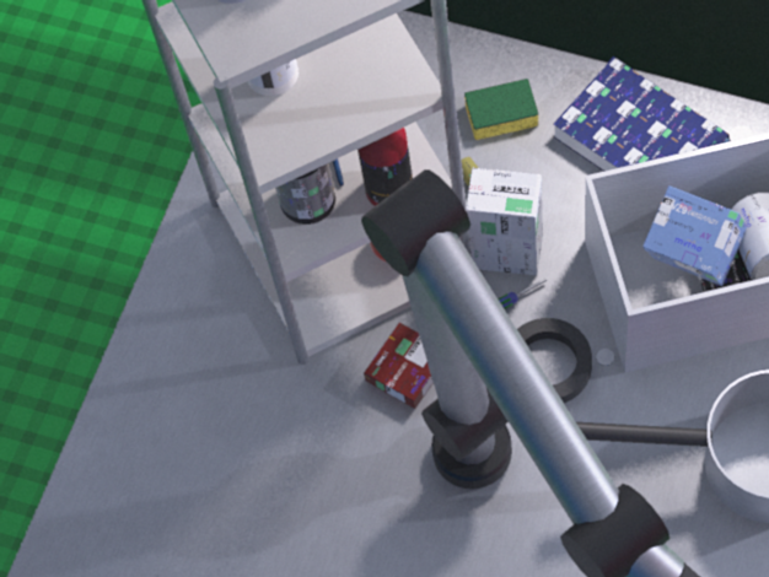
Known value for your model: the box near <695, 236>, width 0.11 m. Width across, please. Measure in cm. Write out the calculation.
Real span ≈ 11.0 cm (your figure)
There's nothing to calculate: the width is 11.0 cm.
